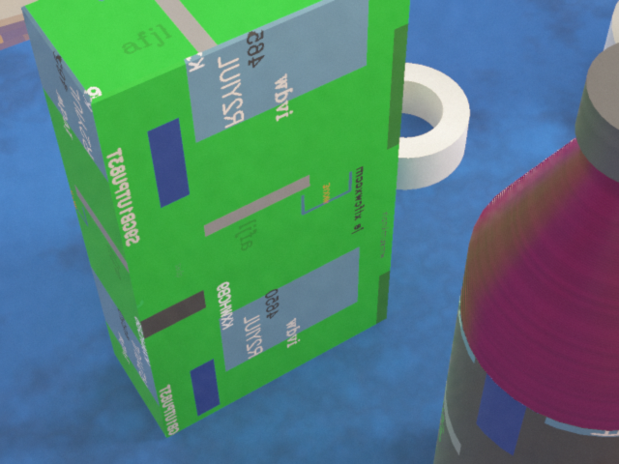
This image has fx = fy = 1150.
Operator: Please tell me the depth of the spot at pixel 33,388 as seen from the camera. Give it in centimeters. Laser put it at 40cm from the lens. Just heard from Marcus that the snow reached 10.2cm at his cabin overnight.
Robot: Depth: 40cm.
